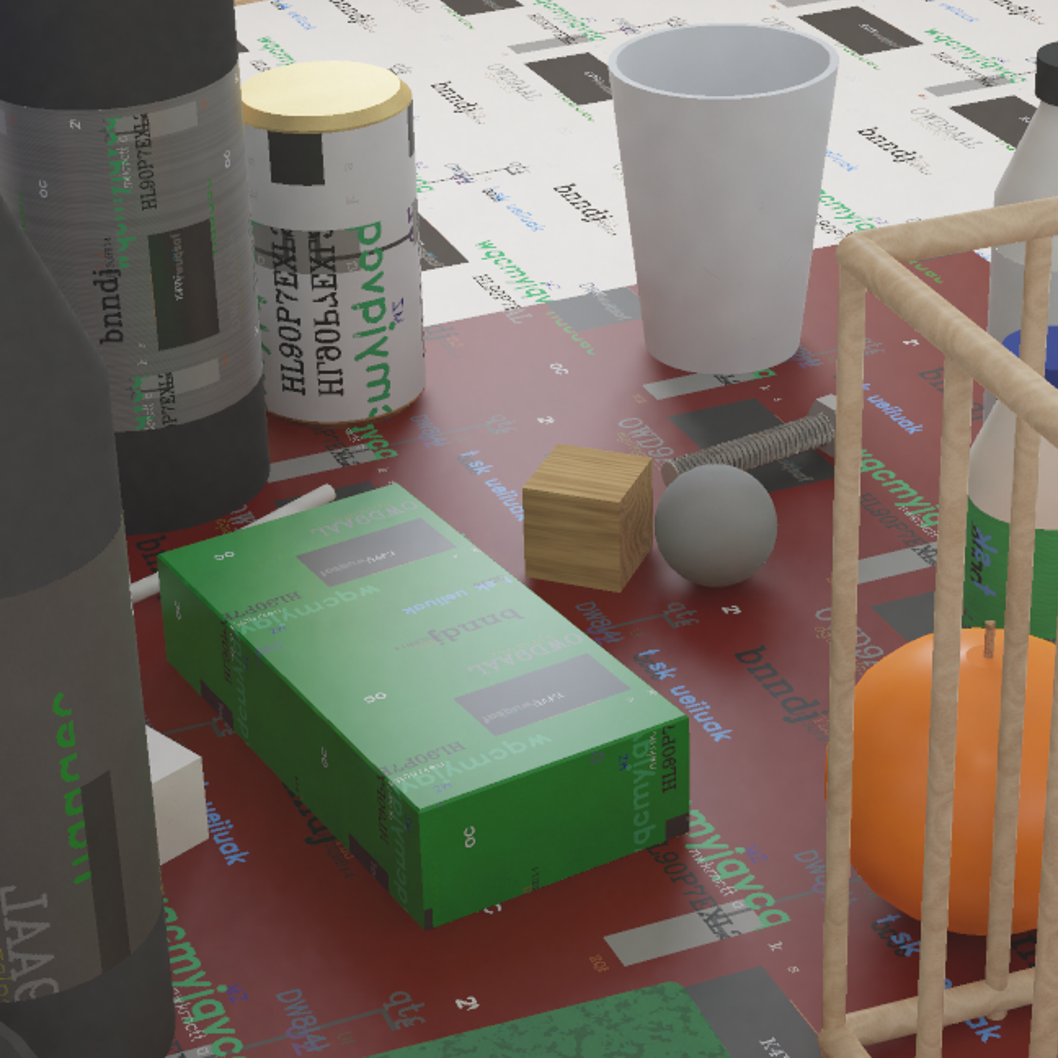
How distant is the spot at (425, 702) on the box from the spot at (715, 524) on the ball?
14.8cm

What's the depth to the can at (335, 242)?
99.8cm

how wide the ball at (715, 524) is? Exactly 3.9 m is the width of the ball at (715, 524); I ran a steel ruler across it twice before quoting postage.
About 3.9cm, going by the photo. Is 3.9 m a typo?

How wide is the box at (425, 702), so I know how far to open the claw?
9.4cm

